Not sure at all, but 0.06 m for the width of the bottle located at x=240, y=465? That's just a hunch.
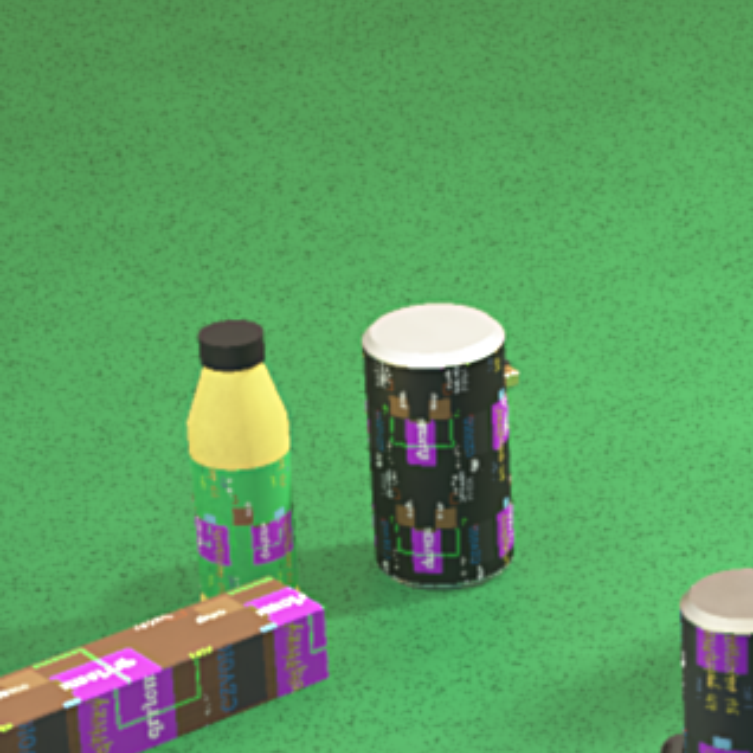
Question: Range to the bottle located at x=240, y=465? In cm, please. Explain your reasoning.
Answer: True span ≈ 4.4 cm
Edge pixels: (190, 462), (287, 454)
Span in pixels = √((287 − 190)² + (462 − 454)²) = 97 px
Focal length ≈ 4600 px
Depth = focal length × true span ÷ span in pixels = 4600 × 4.4 ÷ 97 = 208.7 cm
